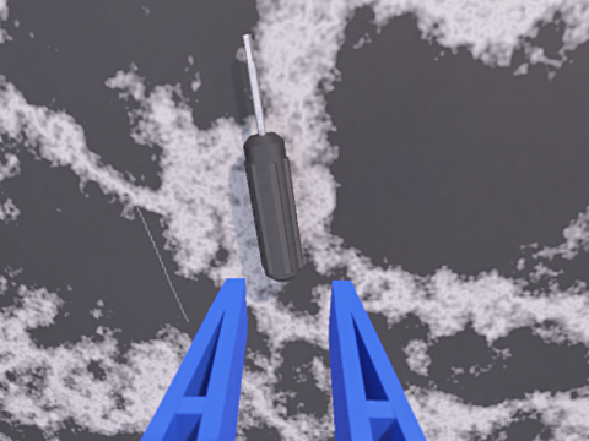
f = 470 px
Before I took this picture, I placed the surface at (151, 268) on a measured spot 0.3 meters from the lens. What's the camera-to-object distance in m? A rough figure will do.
0.3 meters
